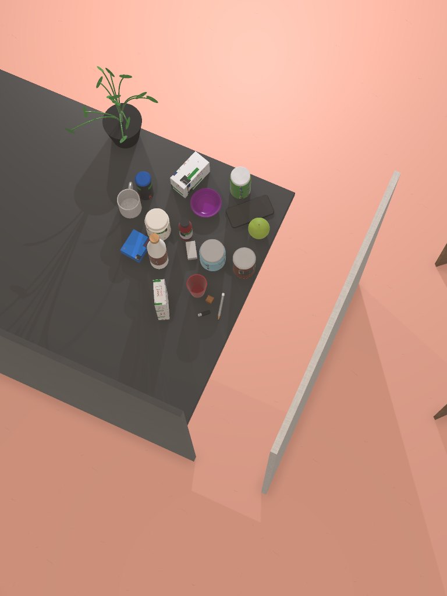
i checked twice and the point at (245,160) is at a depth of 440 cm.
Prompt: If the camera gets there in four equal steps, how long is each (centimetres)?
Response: 110

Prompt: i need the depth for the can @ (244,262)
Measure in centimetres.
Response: 345

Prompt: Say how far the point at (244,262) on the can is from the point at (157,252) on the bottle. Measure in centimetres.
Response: 28

